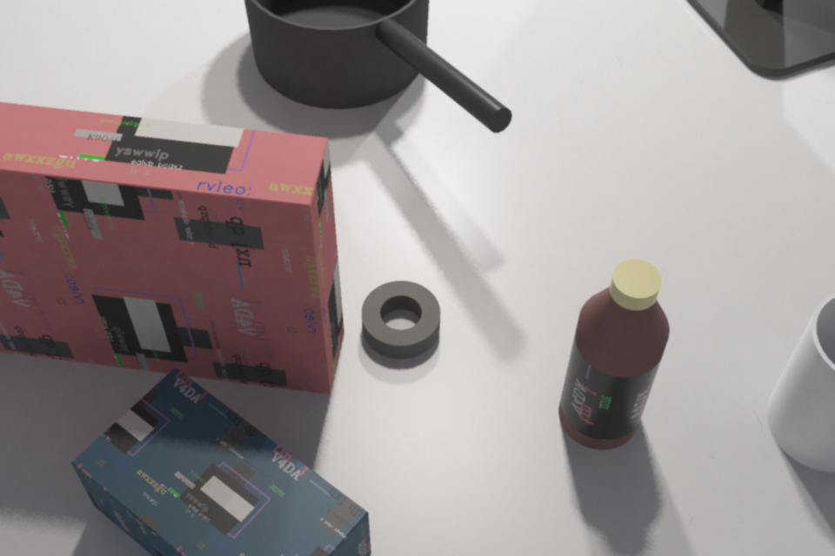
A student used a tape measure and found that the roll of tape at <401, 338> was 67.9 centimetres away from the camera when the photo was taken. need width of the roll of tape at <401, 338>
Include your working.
Depth = 67.9 cm (from the question)
Edge pixels: (362, 320), (439, 320)
Span in pixels = 439 − 362 = 77 px
Focal length ≈ 1090 px
Real span = depth × span in pixels ÷ focal length = 67.9 × 77 ÷ 1090 = 4.8 cm
